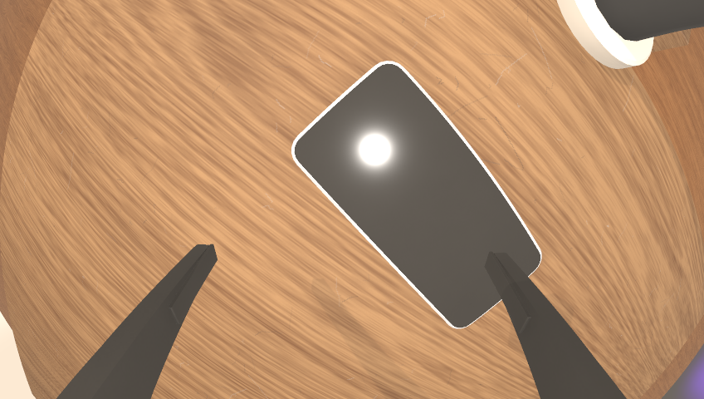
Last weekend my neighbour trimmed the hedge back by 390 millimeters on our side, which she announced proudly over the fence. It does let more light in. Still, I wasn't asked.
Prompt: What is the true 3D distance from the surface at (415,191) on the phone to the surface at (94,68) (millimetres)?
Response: 246 millimeters.

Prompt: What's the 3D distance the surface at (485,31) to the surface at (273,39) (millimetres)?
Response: 118 millimeters.

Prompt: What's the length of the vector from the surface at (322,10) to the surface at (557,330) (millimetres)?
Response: 173 millimeters.

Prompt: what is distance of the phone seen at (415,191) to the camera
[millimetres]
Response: 145 millimeters.

